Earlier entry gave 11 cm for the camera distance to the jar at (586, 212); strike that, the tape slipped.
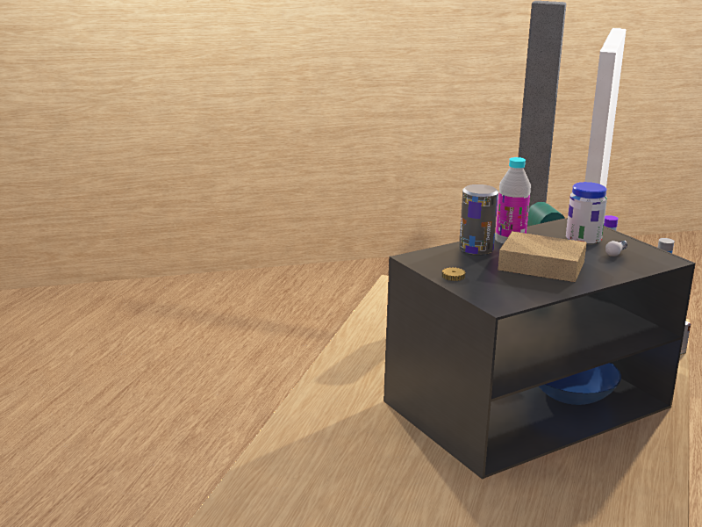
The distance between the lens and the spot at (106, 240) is 414 cm.
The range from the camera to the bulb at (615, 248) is 181 cm.
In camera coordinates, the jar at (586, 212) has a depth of 185 cm.
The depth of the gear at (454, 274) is 171 cm.
